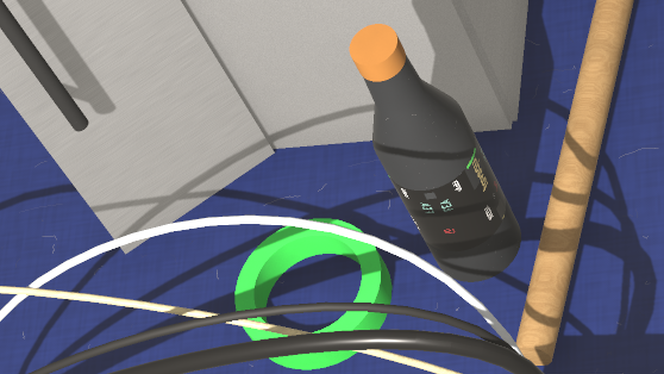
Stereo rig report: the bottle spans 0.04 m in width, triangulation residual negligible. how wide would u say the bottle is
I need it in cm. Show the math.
Actual size ≈ 4.0 cm (from the question)
So the width is 4.0 cm.
